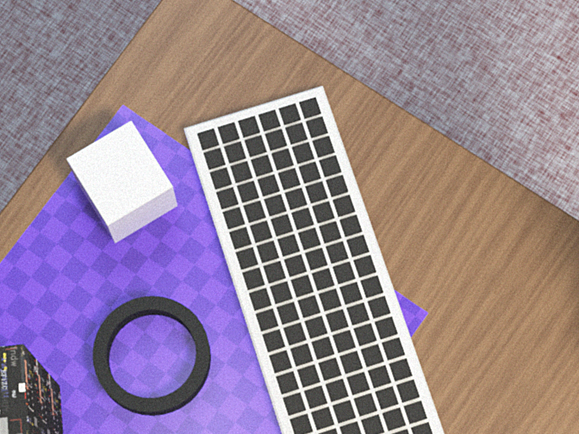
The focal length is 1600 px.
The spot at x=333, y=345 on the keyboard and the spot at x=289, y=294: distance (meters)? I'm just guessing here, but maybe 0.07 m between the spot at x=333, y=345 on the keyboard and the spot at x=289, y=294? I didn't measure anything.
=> 0.06 m.
